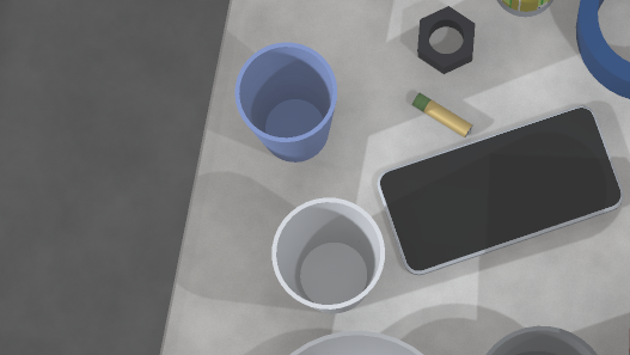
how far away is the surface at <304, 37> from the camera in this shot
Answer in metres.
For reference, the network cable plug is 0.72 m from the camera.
Around 1.96 m.
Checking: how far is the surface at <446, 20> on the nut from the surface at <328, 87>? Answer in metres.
I'd say 0.12 m.
